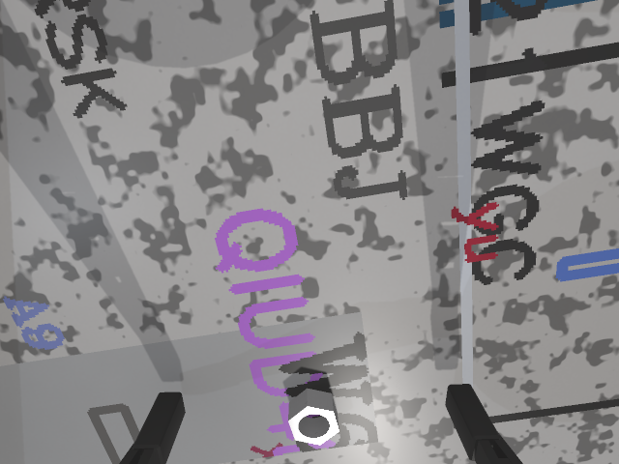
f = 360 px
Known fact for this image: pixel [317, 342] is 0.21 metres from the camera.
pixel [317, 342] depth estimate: 0.21 metres.
